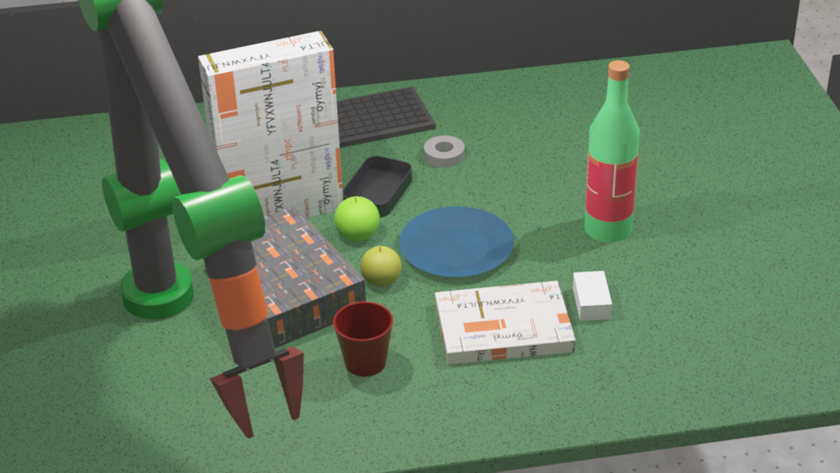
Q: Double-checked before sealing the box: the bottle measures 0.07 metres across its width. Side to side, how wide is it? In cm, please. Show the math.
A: Actual span ≈ 7.0 cm (your figure)
Answer: 7.0 cm
